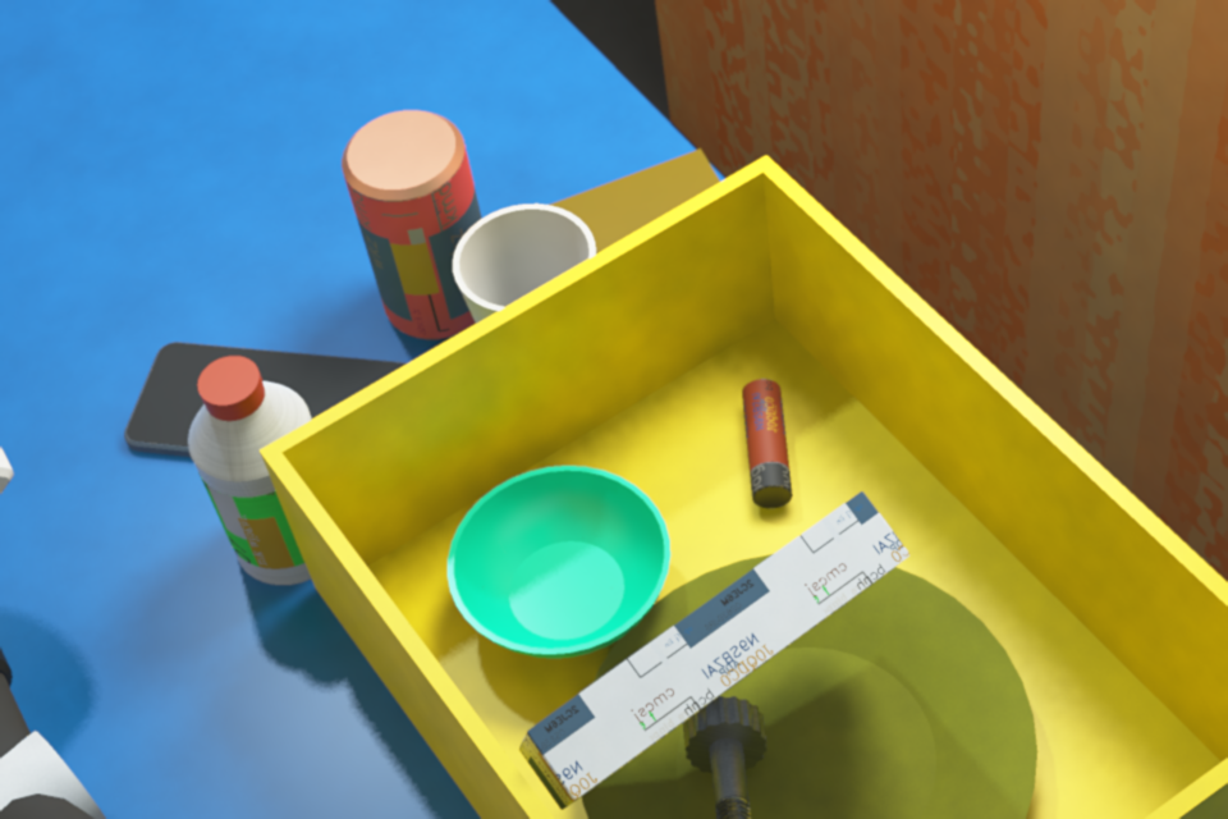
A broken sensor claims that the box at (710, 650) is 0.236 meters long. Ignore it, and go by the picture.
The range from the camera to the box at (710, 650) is 0.906 meters.
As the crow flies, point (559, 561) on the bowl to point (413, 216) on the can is 0.197 meters.
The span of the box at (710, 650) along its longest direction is 0.187 meters.
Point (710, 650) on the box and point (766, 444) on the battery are 0.221 meters apart.
